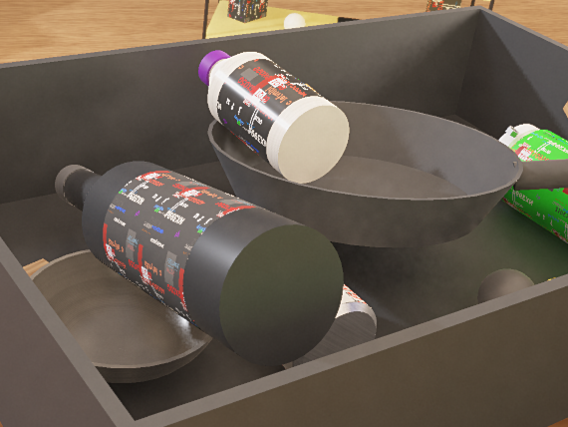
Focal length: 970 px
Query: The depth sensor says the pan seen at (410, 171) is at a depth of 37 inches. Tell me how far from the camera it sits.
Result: 37 inches
